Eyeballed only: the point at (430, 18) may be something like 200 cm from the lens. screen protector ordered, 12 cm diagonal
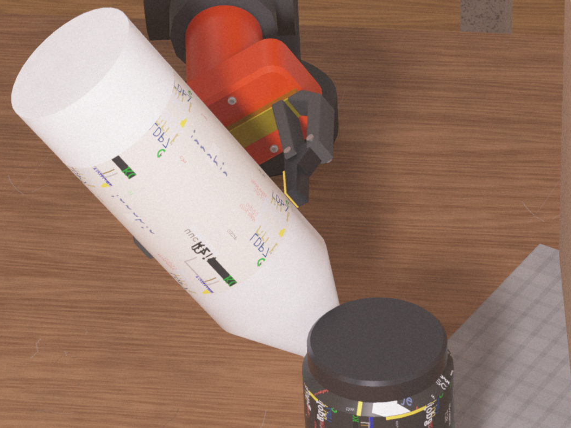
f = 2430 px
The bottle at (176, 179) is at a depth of 127 cm.
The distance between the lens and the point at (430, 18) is 328 cm.
